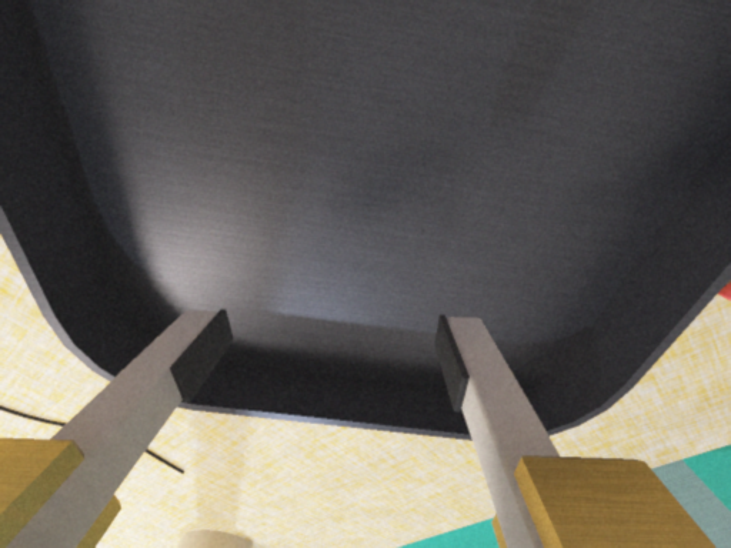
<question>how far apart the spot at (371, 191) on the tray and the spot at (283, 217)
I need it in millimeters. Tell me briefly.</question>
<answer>Straight line: 48 millimetres.</answer>
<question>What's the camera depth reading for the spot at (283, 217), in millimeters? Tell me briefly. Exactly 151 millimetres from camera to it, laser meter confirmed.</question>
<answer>151 millimetres.</answer>
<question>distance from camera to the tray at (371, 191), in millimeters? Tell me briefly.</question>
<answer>That's 143 millimetres.</answer>
